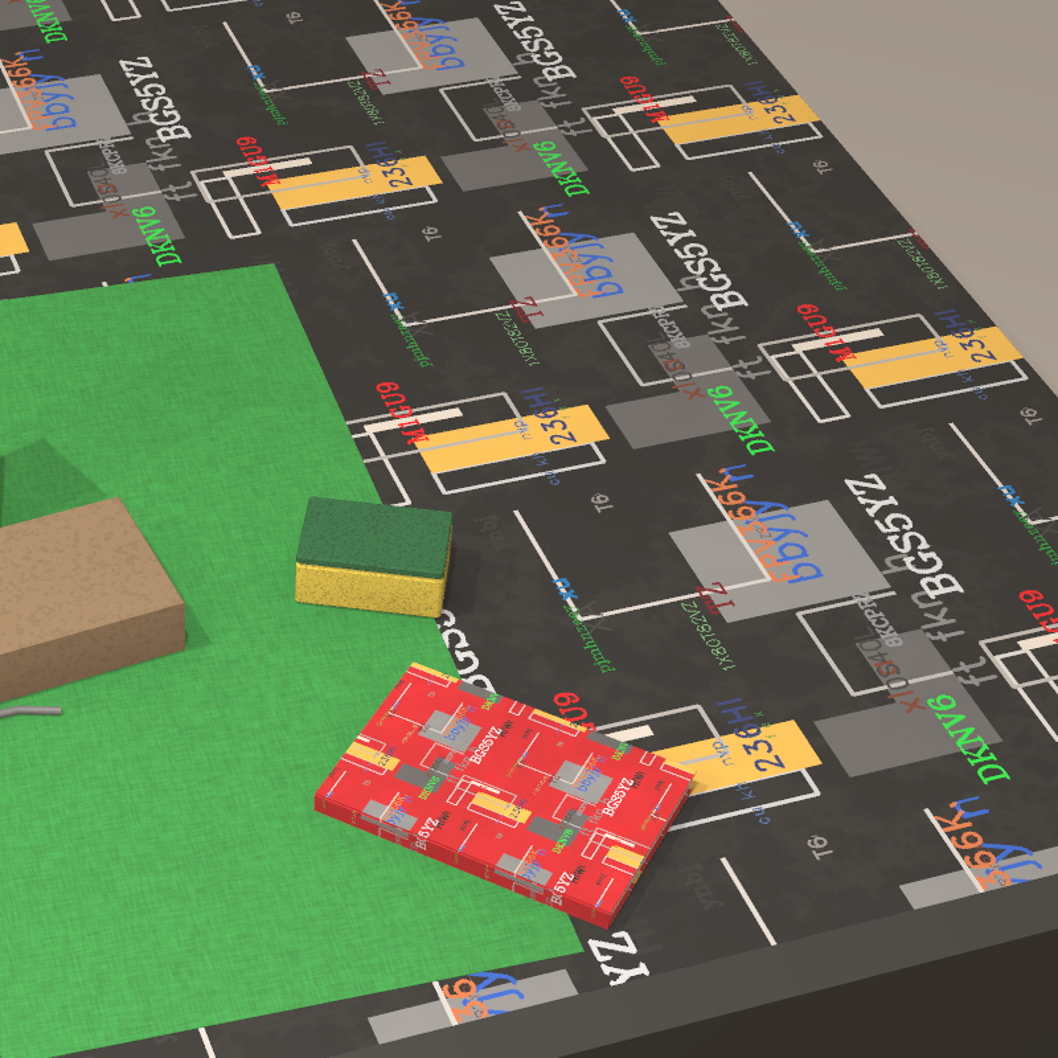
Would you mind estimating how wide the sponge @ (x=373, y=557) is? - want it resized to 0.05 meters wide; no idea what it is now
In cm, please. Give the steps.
Distance from the camera ~ 162.0 cm
Edge pixels: (298, 548), (447, 565)
Size in the image = sqrt((447 - 298)**2 + (565 - 548)**2) = 150 px
Focal length ~ 2820 px
True size = distance from the camera * size in the image / focal length = 162.0 * 150 / 2820 = 8.6 cm
